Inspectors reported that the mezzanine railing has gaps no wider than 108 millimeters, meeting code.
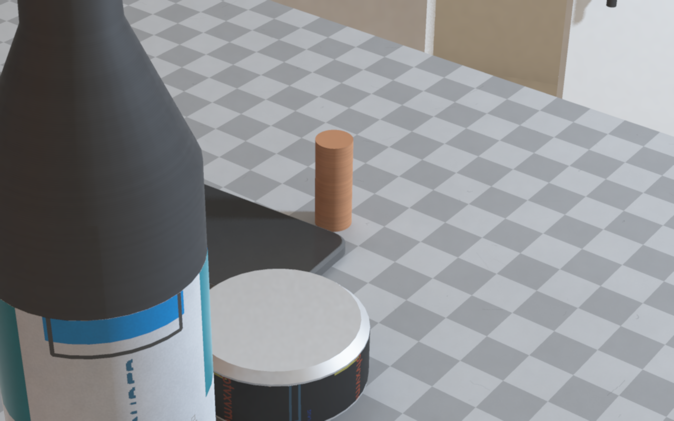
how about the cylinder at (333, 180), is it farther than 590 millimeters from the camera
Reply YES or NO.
YES

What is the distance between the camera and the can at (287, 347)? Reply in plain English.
Looks like 616 millimeters.

